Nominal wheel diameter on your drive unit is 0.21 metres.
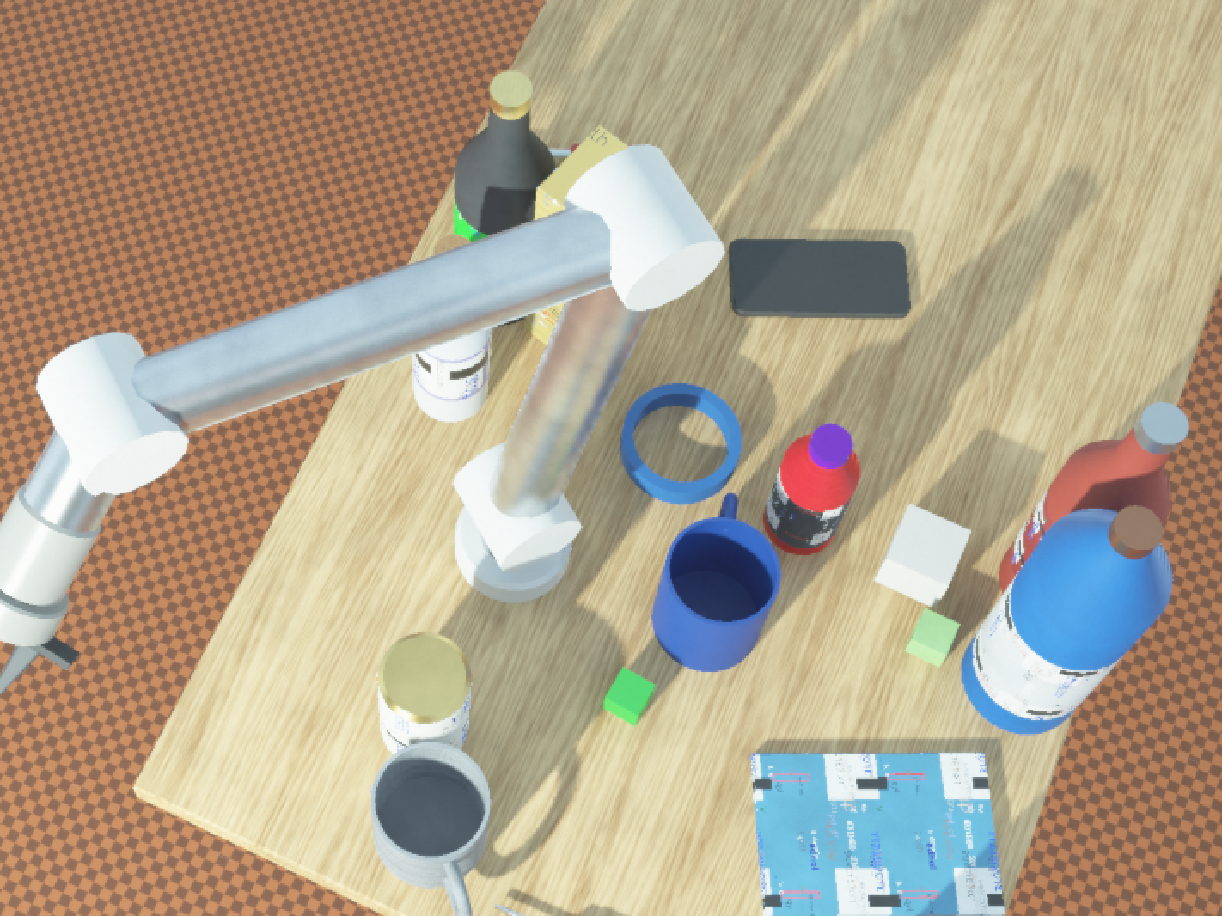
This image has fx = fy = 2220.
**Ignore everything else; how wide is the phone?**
About 0.07 metres.

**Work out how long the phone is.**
About 0.15 metres.

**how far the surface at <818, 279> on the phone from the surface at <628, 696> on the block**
About 0.4 metres.

